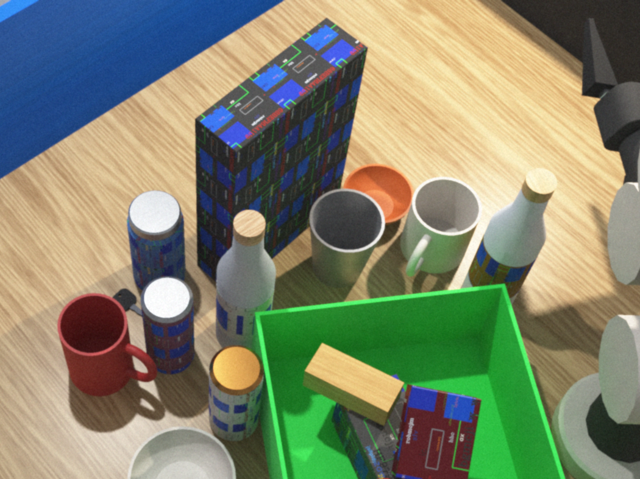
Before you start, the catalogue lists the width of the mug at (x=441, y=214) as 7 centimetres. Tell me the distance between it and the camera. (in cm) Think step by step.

Physical size ≈ 7.0 cm (as stated)
Edges: (406, 219), (470, 239)
Size in the image = √((470 − 406)² + (239 − 219)²) = 67 px
Focal length ≈ 1060 px
Distance = focal length × physical size ÷ size in the image = 1060 × 7.0 ÷ 67 = 110.7 cm
